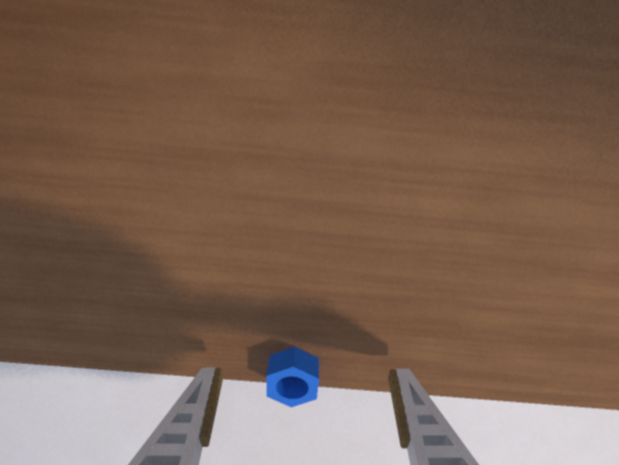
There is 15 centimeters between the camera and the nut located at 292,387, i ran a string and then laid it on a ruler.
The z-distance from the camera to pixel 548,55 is 10 centimeters.
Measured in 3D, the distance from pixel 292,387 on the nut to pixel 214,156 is 10 centimeters.
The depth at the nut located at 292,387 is 15 centimeters.
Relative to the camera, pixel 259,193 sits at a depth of 12 centimeters.
